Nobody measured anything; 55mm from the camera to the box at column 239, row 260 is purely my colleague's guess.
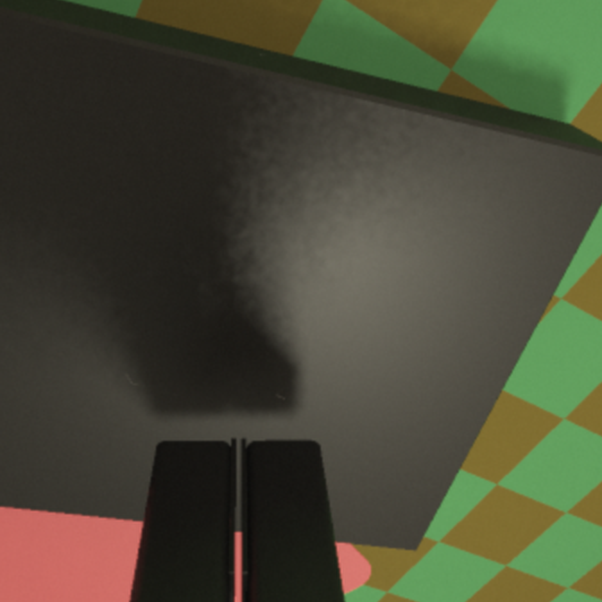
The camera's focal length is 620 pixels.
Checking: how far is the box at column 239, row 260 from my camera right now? Around 108mm.
